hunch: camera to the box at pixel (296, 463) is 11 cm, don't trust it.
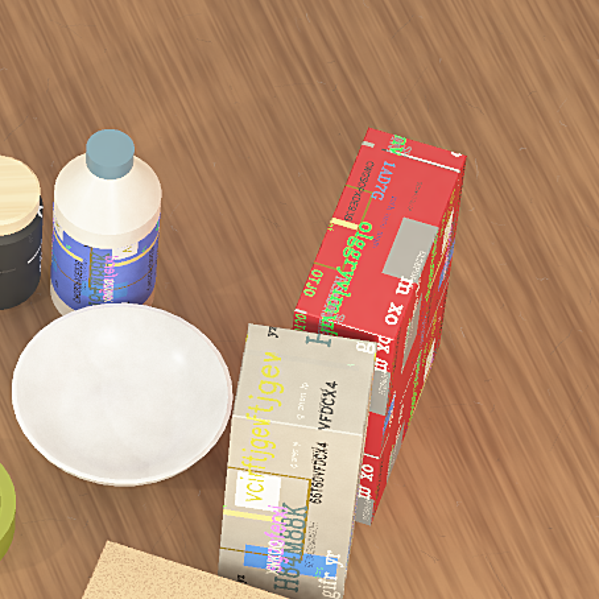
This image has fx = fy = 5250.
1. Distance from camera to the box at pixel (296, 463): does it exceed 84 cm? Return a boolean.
True
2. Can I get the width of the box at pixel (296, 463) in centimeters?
Roughly 8 cm
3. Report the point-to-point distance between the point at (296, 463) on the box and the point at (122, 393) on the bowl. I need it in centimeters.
Roughly 25 cm
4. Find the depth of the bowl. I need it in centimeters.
Roughly 333 cm
